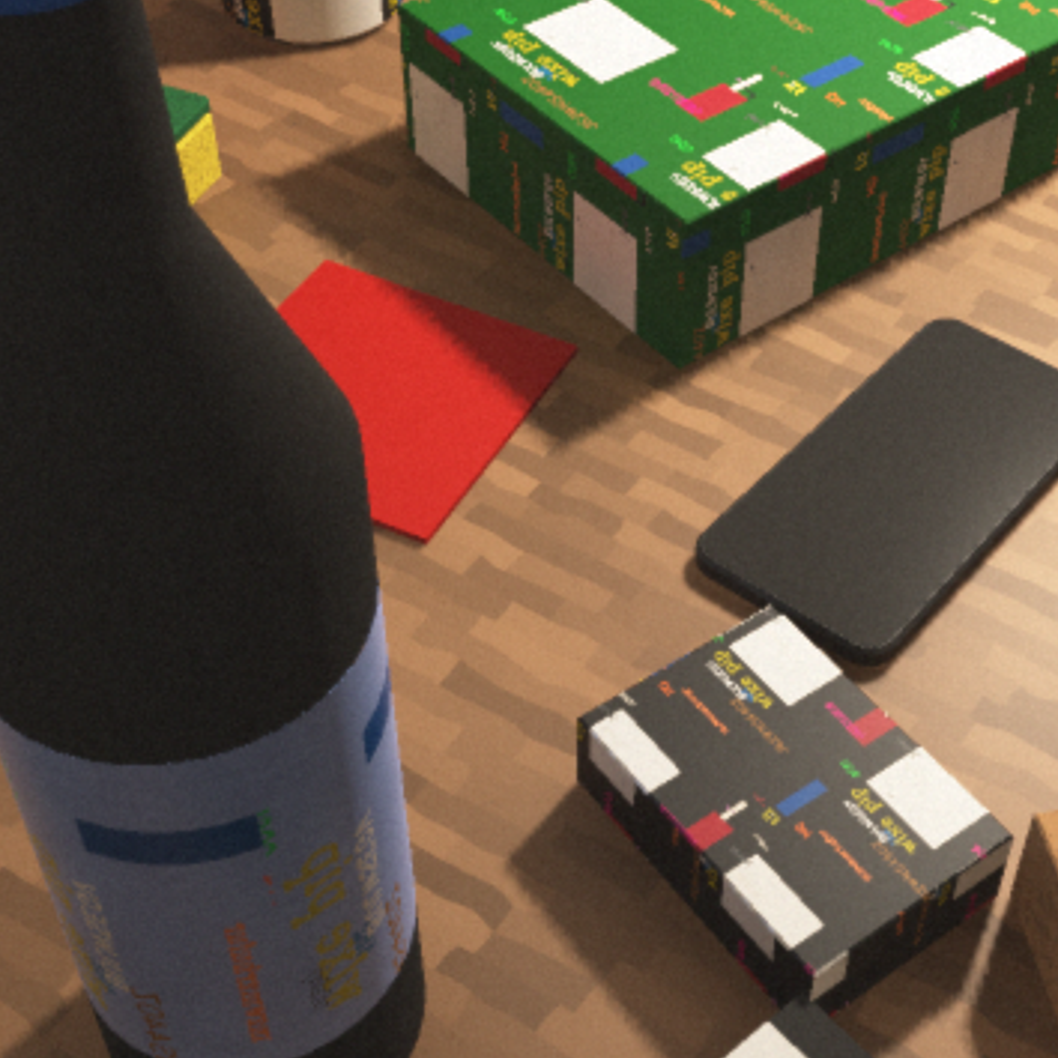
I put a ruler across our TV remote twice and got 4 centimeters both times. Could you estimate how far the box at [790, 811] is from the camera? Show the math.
Actual size: about 9.7 cm
Edge pixels: (671, 668), (920, 950)
Size in pixels = sqrt((920 - 671)^2 + (950 - 668)^2) = 376 px
Focal length: about 1890 px
Depth = focal length * actual size / size in pixels = 1890 * 9.7 / 376 = 48.8 cm
